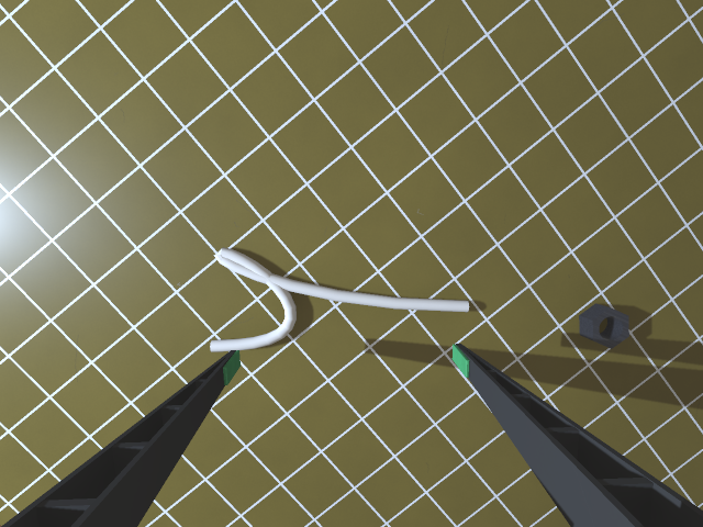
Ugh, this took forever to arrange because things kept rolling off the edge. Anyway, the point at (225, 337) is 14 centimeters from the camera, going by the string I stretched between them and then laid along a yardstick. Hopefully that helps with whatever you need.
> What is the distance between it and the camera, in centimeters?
14
